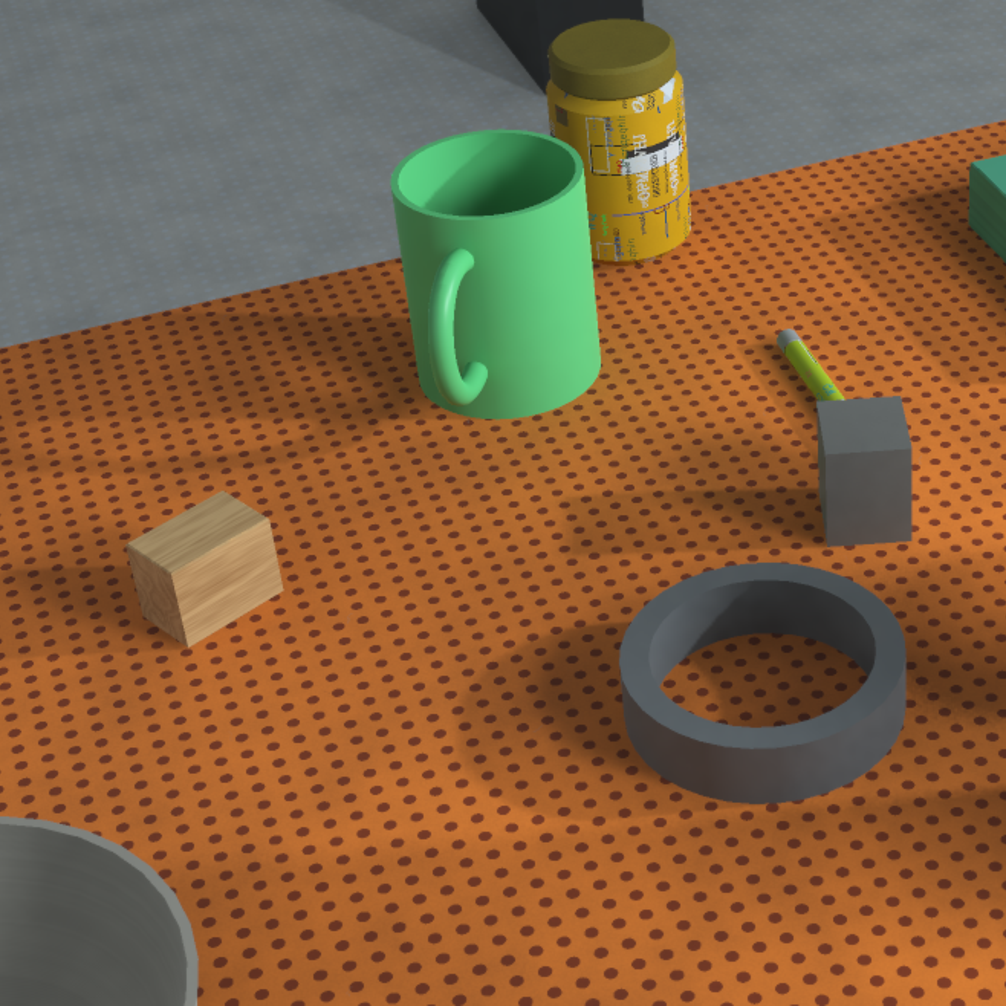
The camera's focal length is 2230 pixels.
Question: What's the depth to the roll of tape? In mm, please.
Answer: 705mm

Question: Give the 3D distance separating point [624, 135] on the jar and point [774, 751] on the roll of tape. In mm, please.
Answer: 350mm

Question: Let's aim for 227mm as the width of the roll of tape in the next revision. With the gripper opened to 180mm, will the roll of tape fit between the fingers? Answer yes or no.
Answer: yes

